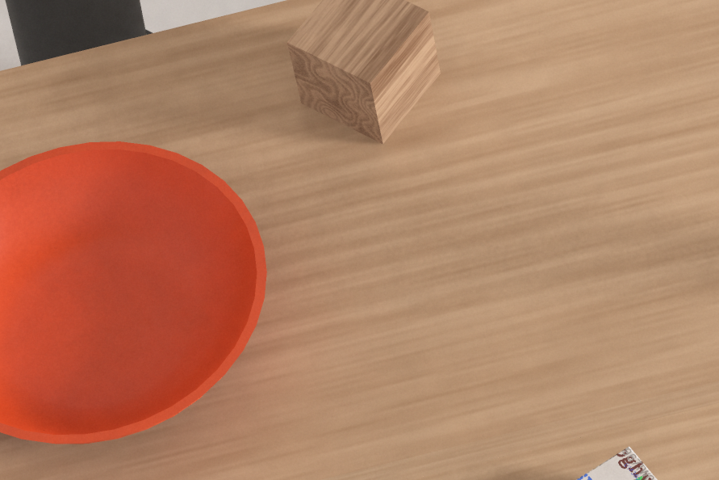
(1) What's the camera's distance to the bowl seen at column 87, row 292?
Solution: 123 cm
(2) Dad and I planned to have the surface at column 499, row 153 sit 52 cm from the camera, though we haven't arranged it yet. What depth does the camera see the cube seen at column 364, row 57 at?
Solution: 123.3 cm
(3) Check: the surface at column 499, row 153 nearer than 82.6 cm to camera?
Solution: No
